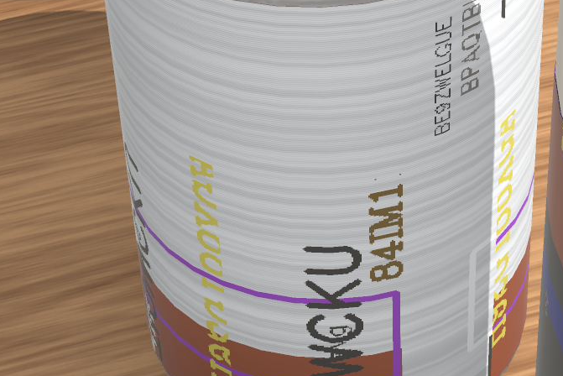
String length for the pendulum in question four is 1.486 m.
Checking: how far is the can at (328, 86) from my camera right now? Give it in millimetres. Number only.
293
